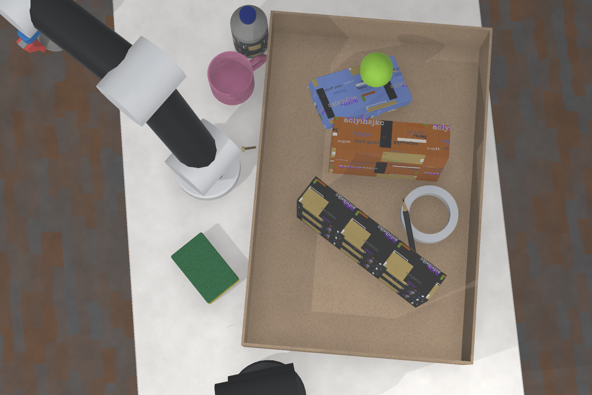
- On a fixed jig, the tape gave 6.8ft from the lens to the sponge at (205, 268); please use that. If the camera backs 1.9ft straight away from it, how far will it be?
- That would be 8.7ft.
